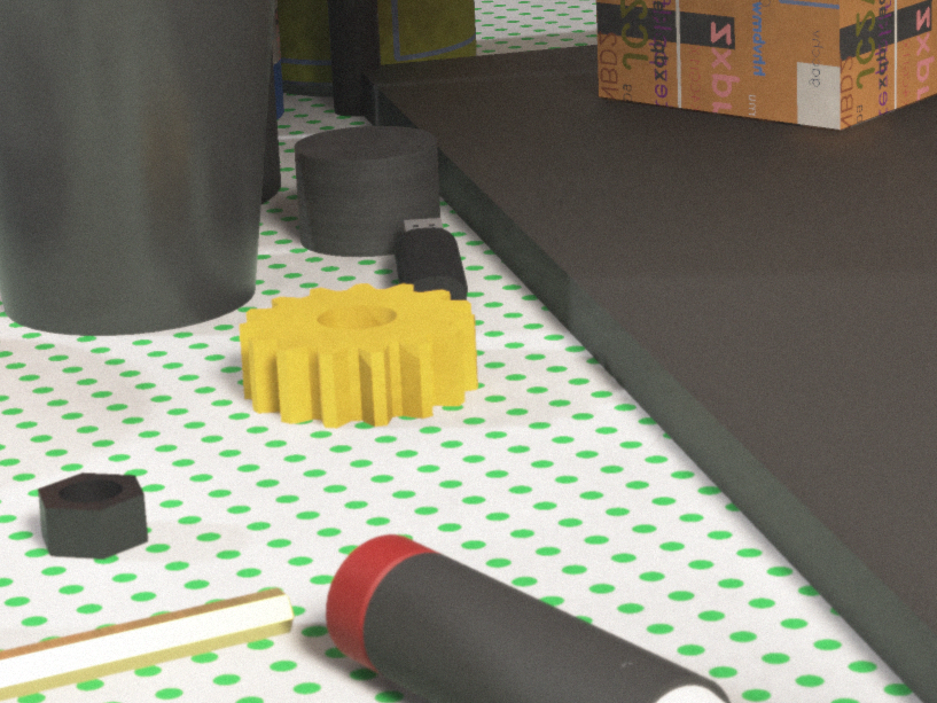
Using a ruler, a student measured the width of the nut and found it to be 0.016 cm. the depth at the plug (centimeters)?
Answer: I'd estimate 54.7 cm.
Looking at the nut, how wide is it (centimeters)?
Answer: Roughly 1.7 cm. The 0.016 cm figure must have the wrong number or unit.
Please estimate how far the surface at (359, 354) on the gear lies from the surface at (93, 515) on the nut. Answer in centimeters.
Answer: Roughly 7.3 cm in a straight line.
